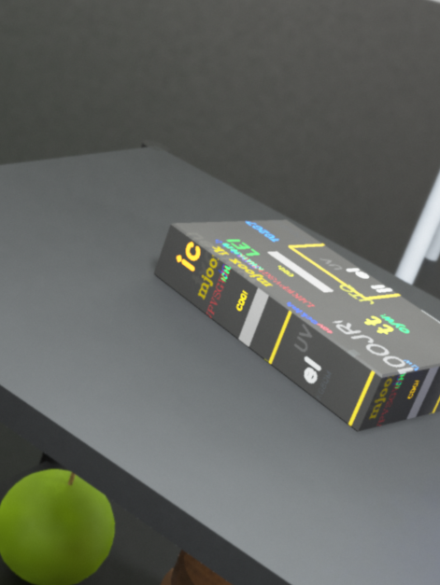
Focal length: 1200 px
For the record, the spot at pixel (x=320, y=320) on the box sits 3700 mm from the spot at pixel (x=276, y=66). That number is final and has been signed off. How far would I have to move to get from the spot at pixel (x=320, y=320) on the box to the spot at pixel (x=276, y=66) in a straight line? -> 3700 mm
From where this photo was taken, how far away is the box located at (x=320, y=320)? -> approx. 613 mm
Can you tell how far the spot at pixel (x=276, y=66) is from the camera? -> approx. 4221 mm
